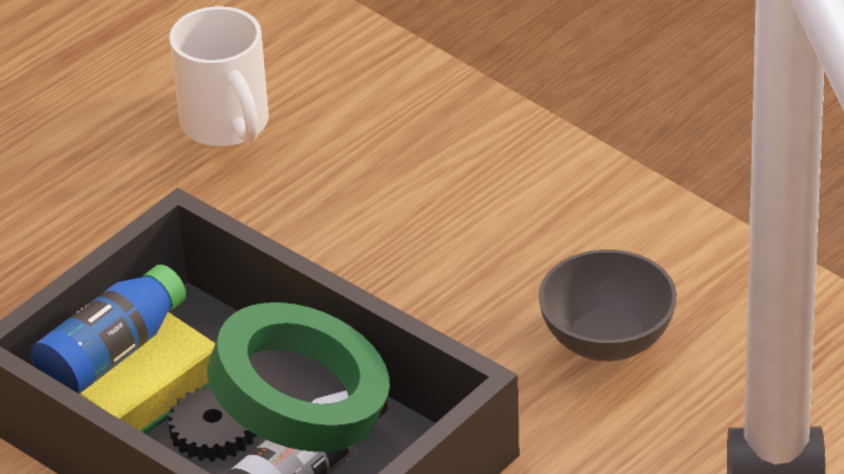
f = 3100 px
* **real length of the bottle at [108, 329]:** 0.4 ft.
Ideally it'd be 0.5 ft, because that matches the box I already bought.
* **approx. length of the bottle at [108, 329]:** 0.4 ft.
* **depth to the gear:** 6.7 ft.
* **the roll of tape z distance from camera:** 6.4 ft.
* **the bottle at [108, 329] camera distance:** 6.6 ft.
